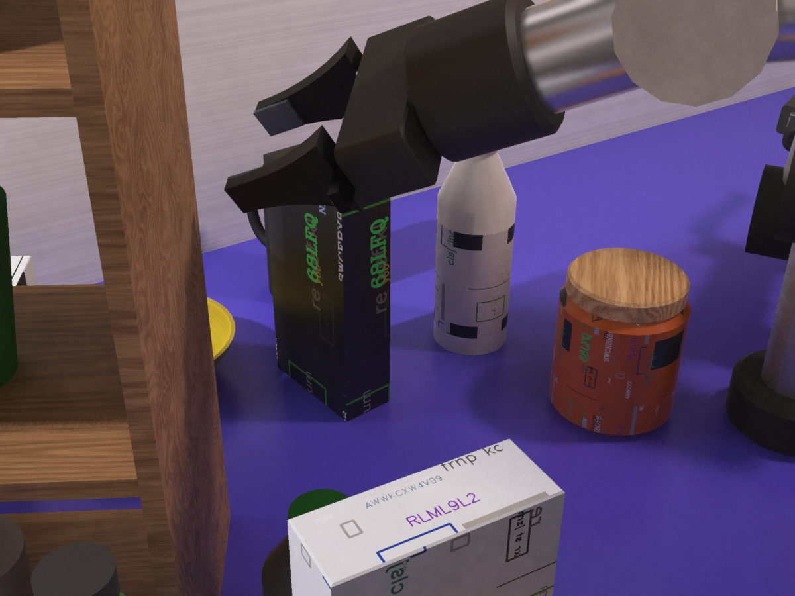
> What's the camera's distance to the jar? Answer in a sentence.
That's 615 mm.
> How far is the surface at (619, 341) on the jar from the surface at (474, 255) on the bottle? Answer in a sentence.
I get 134 mm.
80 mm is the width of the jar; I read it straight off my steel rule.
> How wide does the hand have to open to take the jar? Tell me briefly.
80 mm wide.
